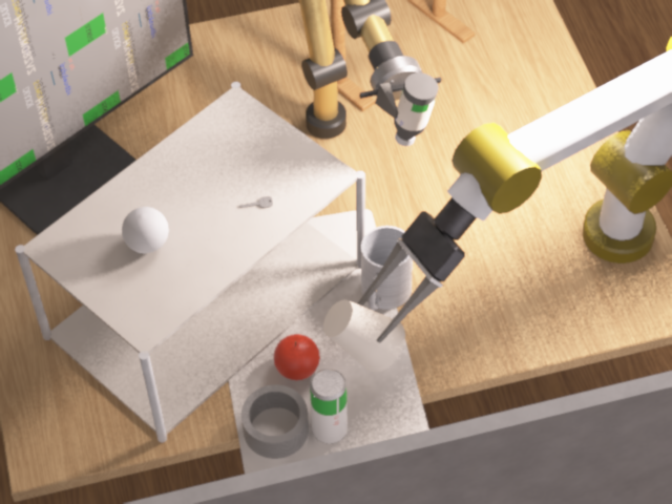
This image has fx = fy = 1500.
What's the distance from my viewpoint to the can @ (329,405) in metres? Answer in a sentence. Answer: The can @ (329,405) has a depth from the camera of 2.15 m.
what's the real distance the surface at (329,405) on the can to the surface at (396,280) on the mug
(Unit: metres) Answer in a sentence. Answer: Between the surface at (329,405) on the can and the surface at (396,280) on the mug, the distance is 0.27 m.
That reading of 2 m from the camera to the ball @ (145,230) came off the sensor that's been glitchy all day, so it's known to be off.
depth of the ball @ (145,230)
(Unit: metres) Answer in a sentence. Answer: Along the camera's viewing axis, the ball @ (145,230) is 2.12 m out.
